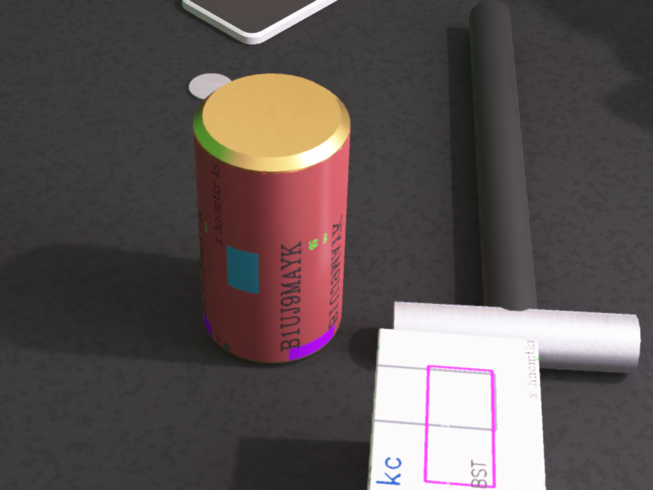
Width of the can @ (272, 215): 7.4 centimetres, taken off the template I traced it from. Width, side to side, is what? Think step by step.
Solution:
Real span = 7.4 cm (from the question)
So the width is 7.4 cm.
